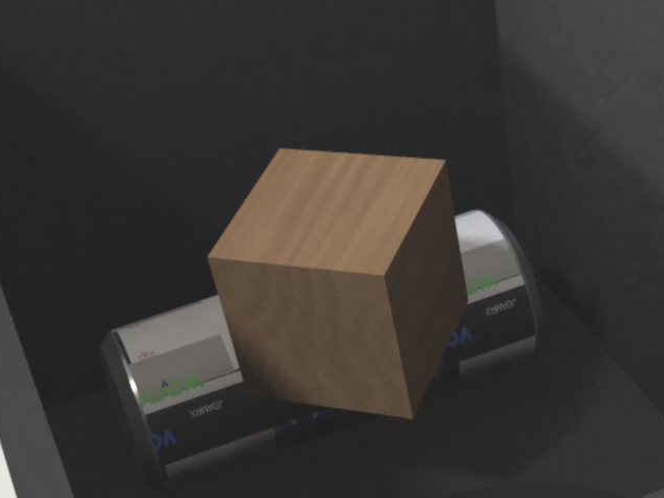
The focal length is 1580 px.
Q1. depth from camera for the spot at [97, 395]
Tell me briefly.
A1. Roughly 54.3 centimetres.

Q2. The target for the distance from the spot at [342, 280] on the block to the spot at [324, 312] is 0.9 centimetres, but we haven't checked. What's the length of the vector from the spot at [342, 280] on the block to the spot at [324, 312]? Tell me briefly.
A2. Just about 1.4 centimetres.

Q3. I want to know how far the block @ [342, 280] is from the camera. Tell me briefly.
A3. 40.9 centimetres from the camera.

